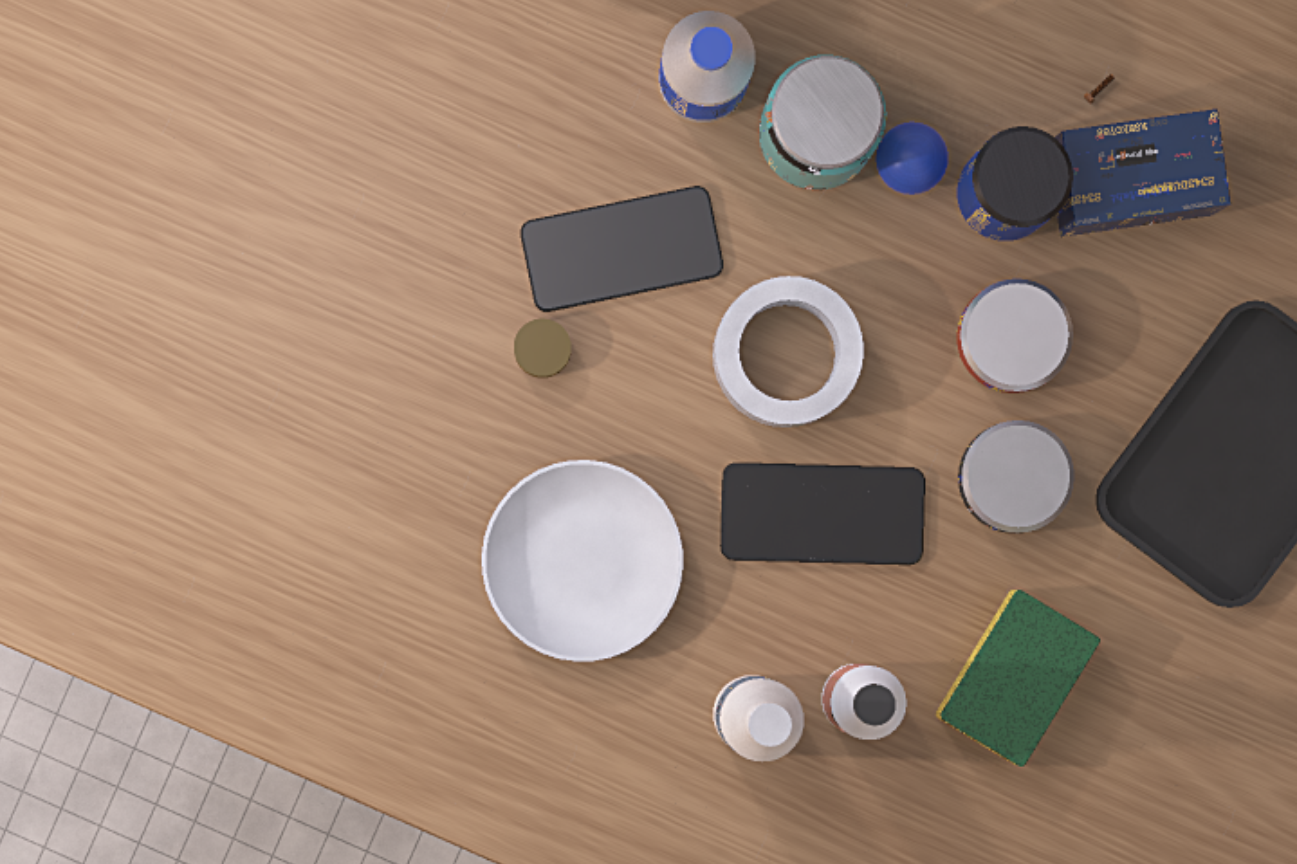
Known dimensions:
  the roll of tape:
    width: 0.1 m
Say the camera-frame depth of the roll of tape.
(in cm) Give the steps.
True span ≈ 10.0 cm (as stated)
Opposite edges: (734, 405), (841, 298)
Span in the image = √((841 - 734)² + (405 - 298)²) = 151 px
Focal length ≈ 3520 px
Distance = focal length · true span / span in the image = 3520 · 10.0 / 151 = 233.1 cm
